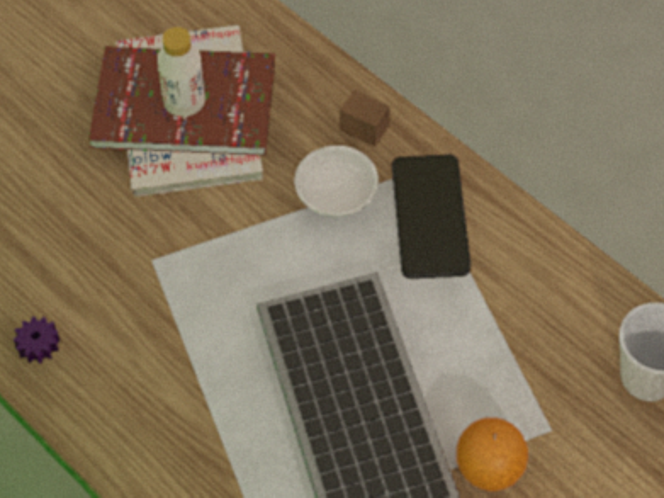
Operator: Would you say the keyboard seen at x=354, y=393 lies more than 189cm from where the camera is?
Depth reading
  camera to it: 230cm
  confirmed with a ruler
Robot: yep
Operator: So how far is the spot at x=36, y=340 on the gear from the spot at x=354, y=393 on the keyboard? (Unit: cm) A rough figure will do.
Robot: 45
